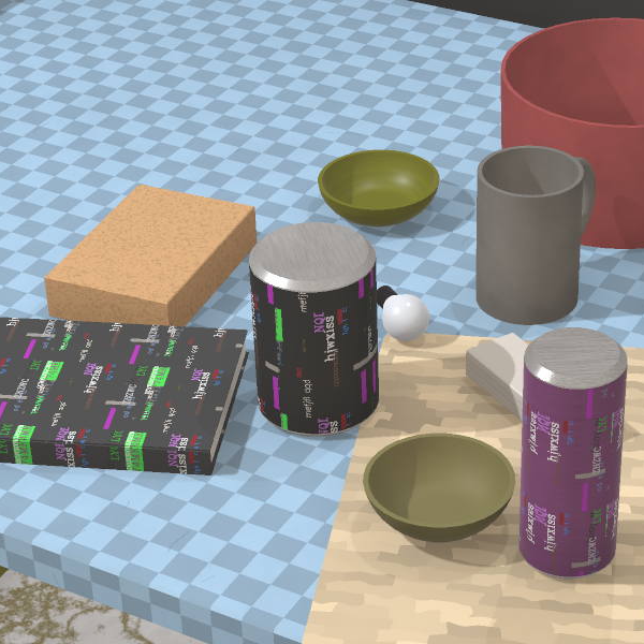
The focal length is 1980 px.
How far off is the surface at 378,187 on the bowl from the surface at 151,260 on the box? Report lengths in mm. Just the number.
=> 203
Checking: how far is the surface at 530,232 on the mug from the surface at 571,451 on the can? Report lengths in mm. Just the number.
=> 254
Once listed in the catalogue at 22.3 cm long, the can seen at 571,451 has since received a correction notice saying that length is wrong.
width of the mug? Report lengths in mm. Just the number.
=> 66
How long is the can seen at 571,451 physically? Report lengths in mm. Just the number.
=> 139
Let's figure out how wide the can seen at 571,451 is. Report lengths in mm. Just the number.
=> 51
